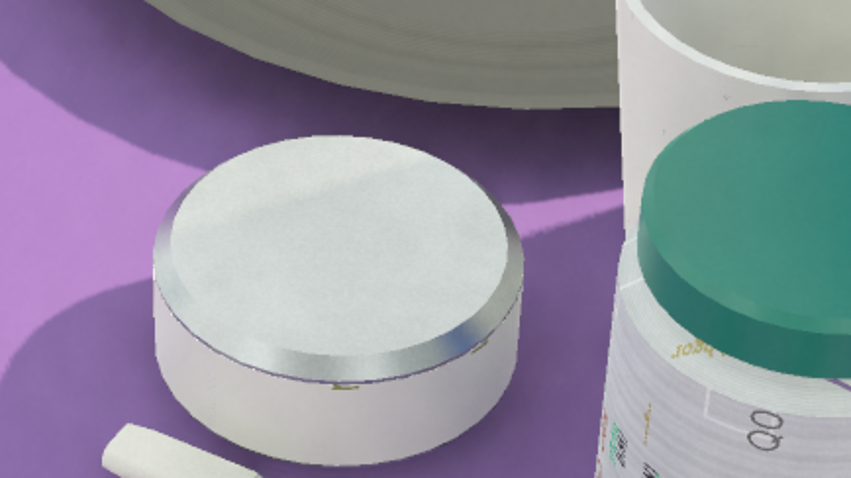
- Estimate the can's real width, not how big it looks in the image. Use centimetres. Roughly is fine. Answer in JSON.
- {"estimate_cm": 8}
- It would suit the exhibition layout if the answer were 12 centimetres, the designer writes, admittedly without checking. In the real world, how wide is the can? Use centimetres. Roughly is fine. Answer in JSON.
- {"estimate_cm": 8}
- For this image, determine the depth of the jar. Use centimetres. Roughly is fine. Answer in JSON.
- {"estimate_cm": 57}
